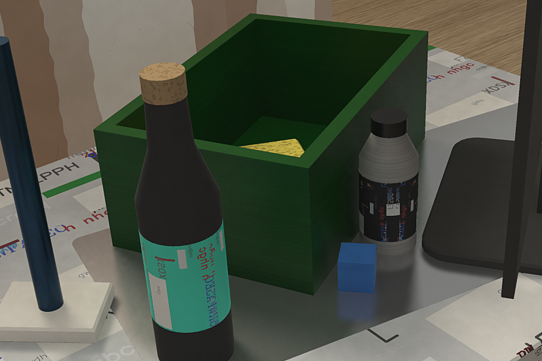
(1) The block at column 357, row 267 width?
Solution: about 0.031 metres
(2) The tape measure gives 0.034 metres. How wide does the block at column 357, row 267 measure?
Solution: 0.034 metres
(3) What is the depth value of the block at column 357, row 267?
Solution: about 0.813 metres
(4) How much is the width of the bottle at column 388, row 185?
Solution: about 0.054 metres
